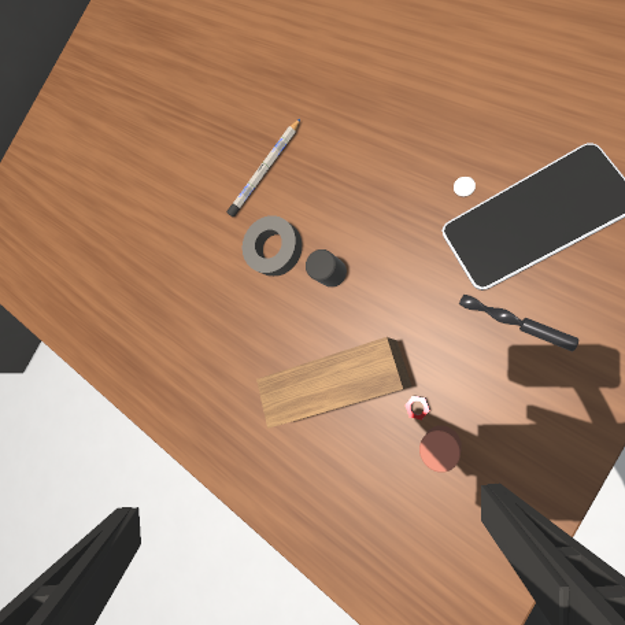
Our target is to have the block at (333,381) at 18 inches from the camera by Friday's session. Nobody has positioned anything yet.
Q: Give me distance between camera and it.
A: 15 inches
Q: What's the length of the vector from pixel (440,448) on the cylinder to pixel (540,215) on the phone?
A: 9 inches
